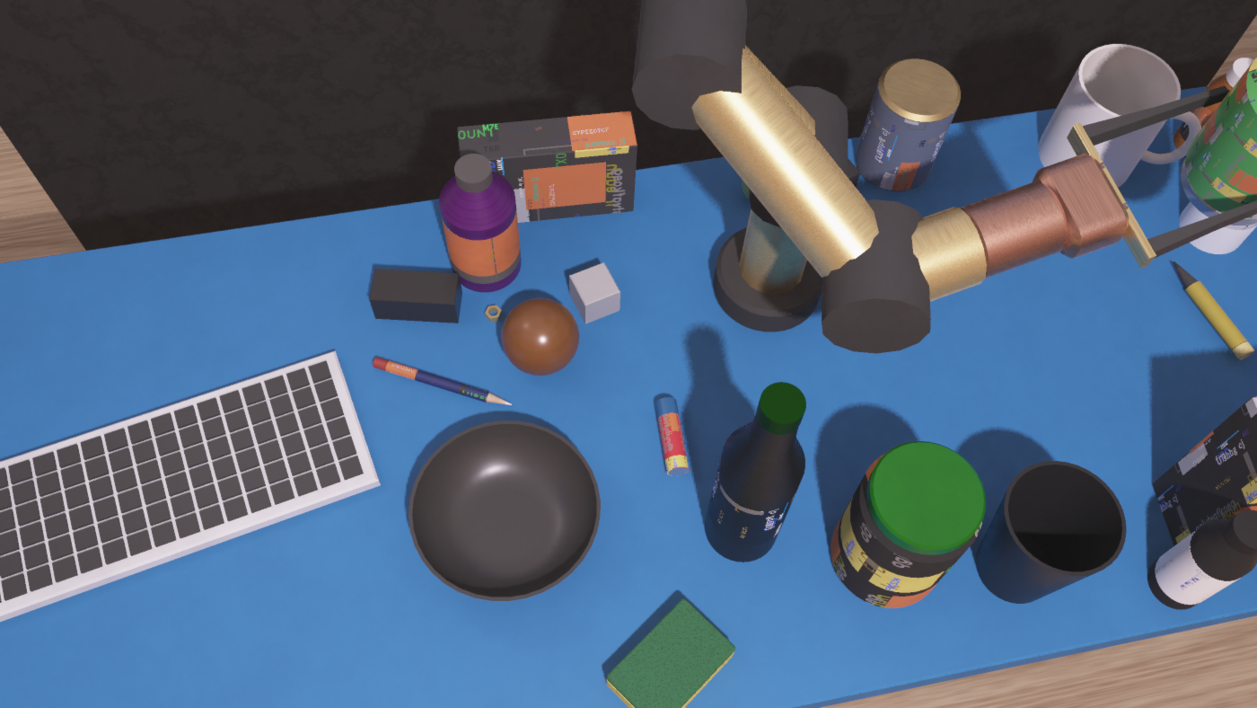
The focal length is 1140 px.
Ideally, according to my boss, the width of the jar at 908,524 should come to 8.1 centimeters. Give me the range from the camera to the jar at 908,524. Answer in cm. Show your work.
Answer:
Physical span ≈ 8.6 cm
Opposite edges: (860, 482), (953, 565)
Span in the image = √((953 − 860)² + (565 − 482)²) = 125 px
Distance from the camera = focal length × physical span ÷ span in the image = 1140 × 8.6 ÷ 125 = 78.4 cm
